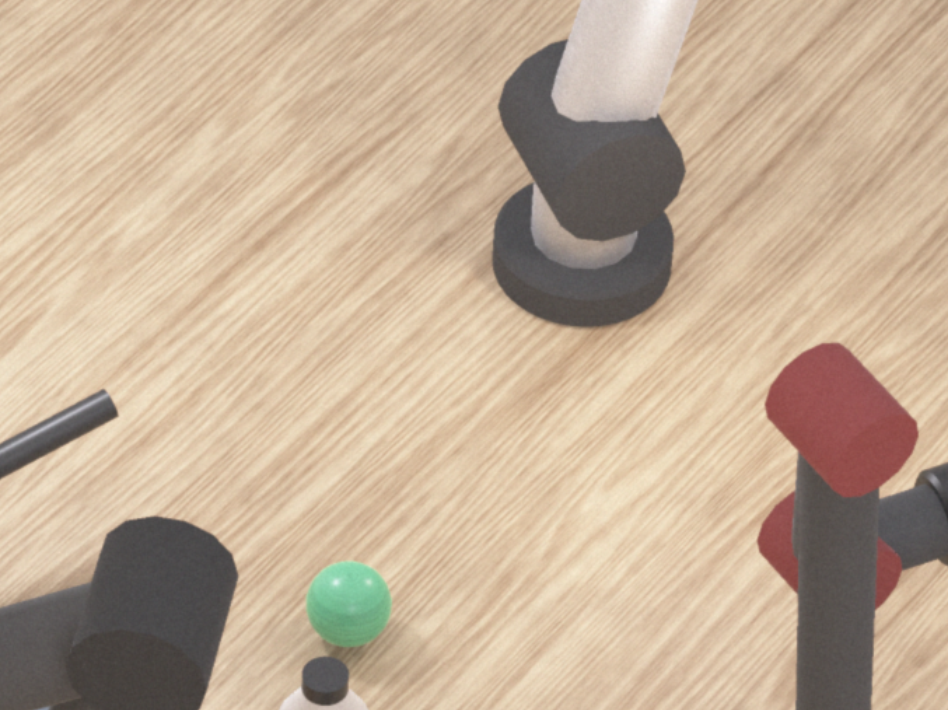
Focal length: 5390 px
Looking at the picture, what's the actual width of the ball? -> approx. 0.2 ft
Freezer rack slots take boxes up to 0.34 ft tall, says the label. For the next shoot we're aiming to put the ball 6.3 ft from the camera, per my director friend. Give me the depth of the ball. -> approx. 11.7 ft
